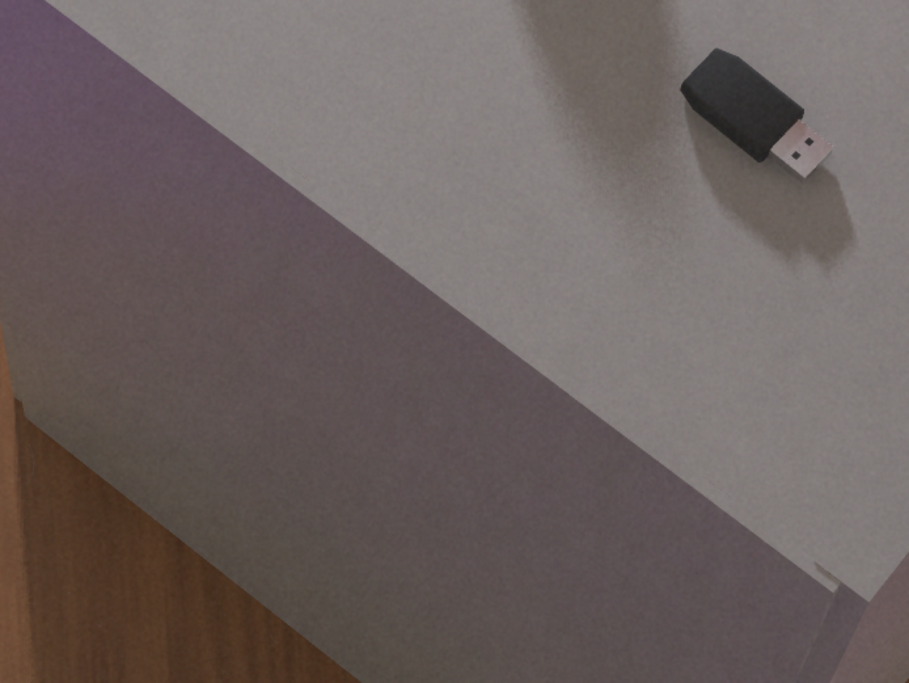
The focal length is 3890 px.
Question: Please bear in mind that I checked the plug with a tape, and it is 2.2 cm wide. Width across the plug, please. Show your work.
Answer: Actual size = 2.2 cm, as given
So the width is 2.2 cm.
